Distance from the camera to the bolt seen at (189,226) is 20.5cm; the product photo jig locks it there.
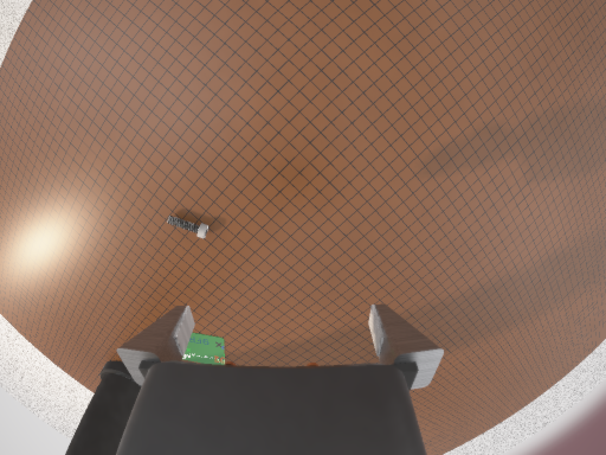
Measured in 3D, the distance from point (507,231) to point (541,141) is 8.2cm.
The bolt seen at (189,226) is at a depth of 20.5cm.
